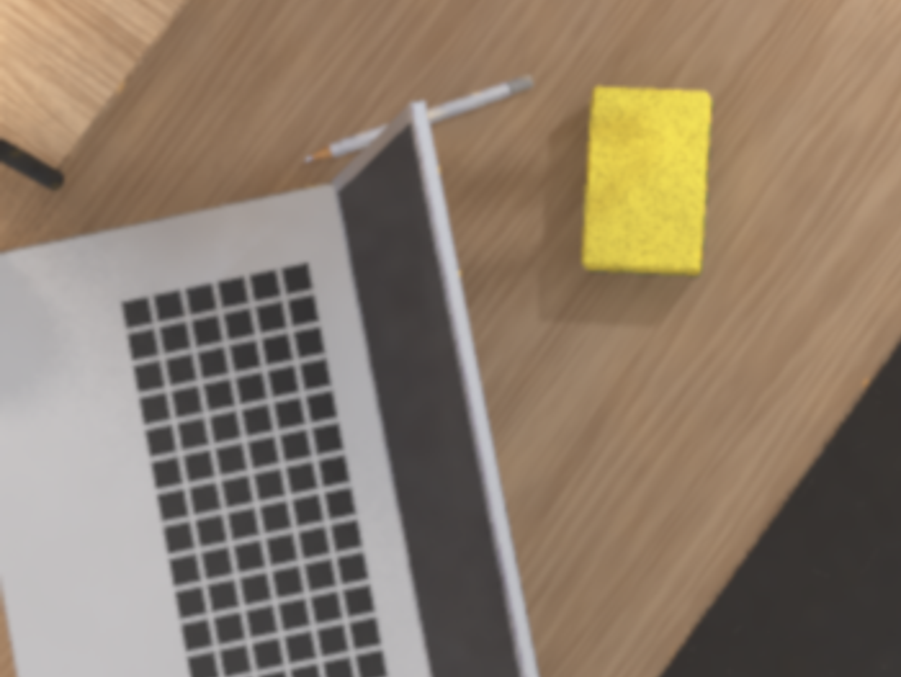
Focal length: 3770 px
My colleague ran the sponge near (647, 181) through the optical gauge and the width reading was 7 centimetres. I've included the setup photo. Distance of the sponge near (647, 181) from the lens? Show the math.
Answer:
Physical size ≈ 7.0 cm, as given
Edge pixels: (588, 178), (707, 184)
Size in pixels = √((707 − 588)² + (184 − 178)²) = 119 px
Distance = focal length × physical size ÷ size in pixels = 3770 × 7.0 ÷ 119 = 221.8 cm
